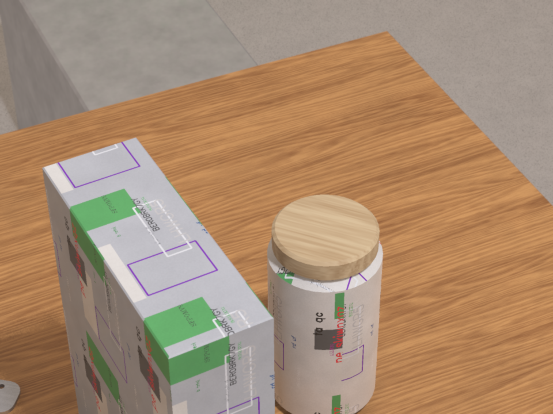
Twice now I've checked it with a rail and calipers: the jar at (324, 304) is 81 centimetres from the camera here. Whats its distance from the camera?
81 centimetres

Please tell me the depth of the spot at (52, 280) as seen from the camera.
98.5 centimetres

